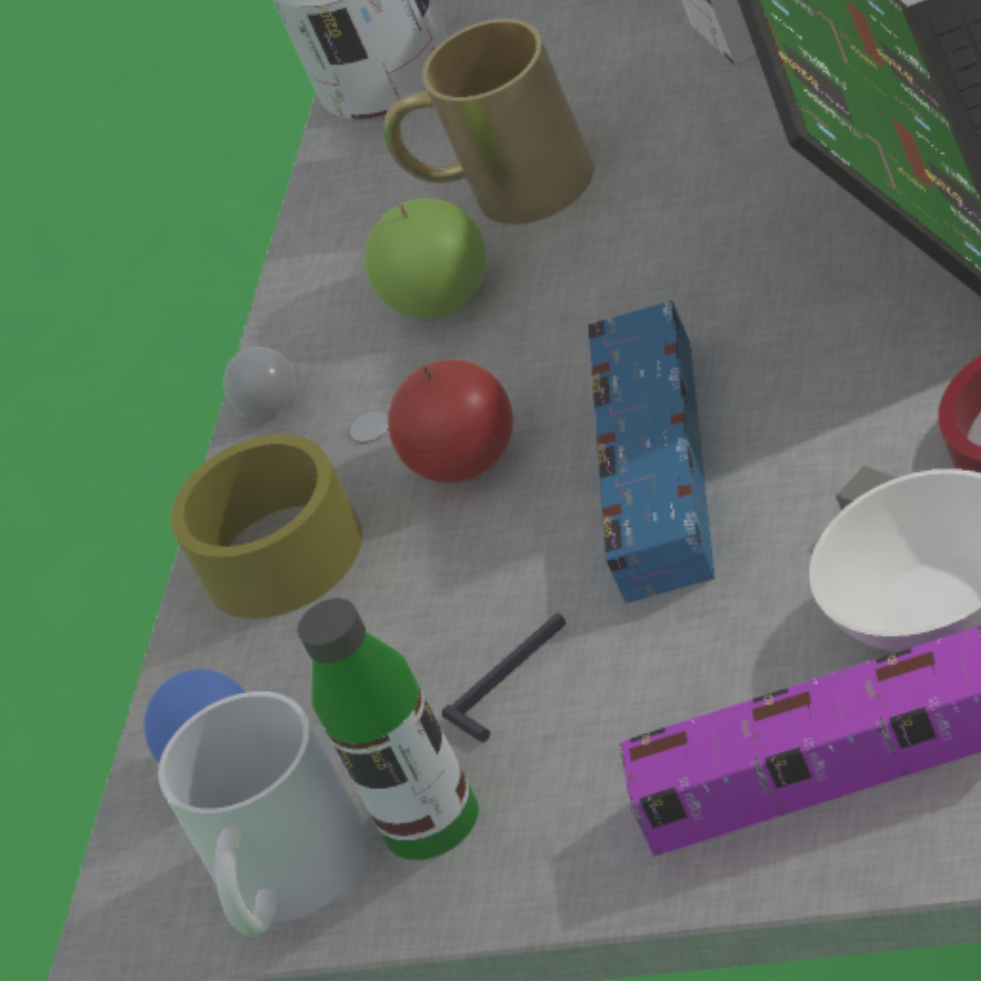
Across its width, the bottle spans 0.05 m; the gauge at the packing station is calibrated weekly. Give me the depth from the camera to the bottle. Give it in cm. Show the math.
Actual span = 5.0 cm (from the question)
Edges: (335, 751), (427, 704)
Span in the image = sqrt((427 - 335)**2 + (751 - 704)**2) = 103 px
Focal length ~ 4290 px
Distance = focal length * actual span / span in the image = 4290 * 5.0 / 103 = 208.3 cm
